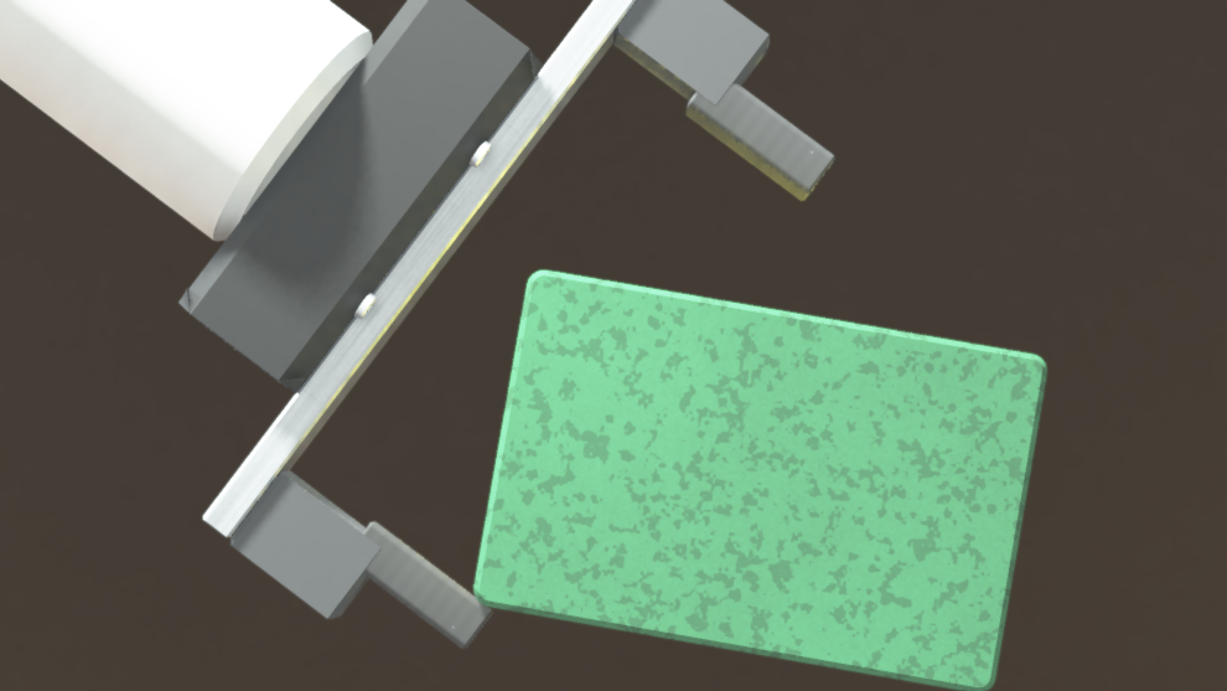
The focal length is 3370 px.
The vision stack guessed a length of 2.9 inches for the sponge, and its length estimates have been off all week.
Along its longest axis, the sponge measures 3.6 inches.
